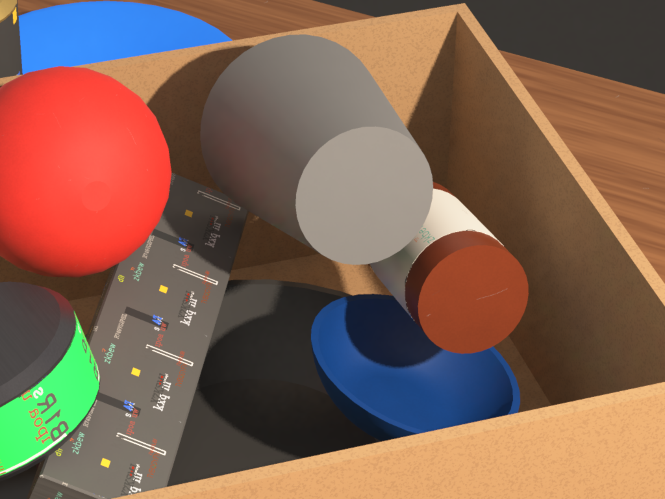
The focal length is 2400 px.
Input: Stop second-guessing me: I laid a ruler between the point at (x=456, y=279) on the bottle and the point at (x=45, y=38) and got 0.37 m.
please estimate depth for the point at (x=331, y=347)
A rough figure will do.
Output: 0.95 m
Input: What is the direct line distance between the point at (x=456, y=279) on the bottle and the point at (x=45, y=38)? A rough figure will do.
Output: 0.37 m
